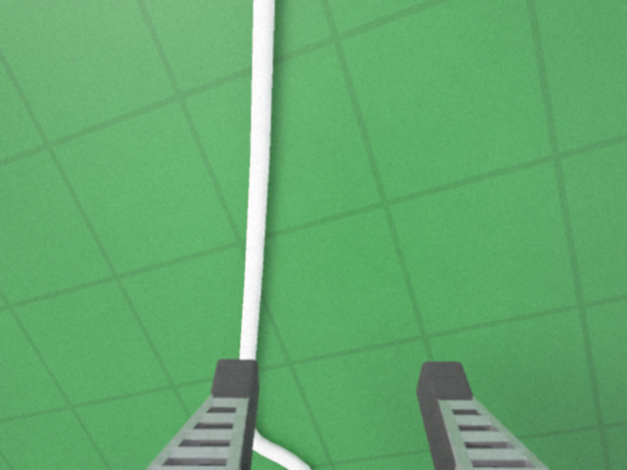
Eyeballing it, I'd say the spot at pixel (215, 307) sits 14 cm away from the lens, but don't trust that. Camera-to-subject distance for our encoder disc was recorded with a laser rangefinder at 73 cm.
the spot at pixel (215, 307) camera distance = 17.6 cm
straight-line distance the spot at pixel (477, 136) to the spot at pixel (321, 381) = 10.8 cm
